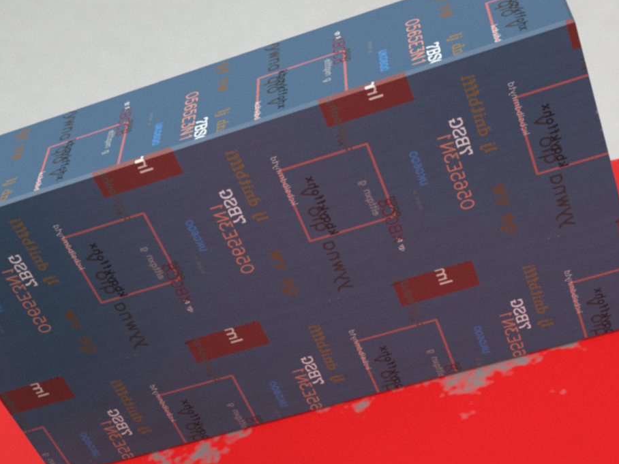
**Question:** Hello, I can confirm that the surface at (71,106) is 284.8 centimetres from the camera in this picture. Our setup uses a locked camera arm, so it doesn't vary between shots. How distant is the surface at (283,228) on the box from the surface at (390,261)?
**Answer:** 3.9 centimetres

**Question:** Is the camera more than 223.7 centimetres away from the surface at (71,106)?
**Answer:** yes

